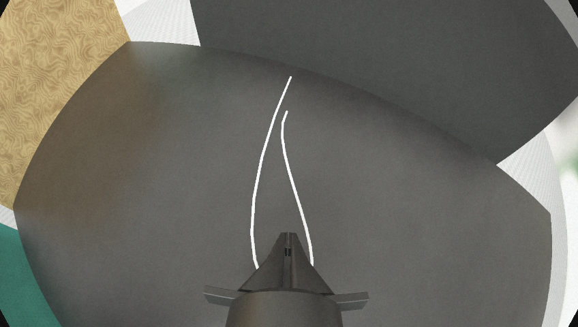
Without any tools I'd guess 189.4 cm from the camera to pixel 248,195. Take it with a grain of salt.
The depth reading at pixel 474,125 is 51.5 cm.
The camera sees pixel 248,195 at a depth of 22.1 cm.
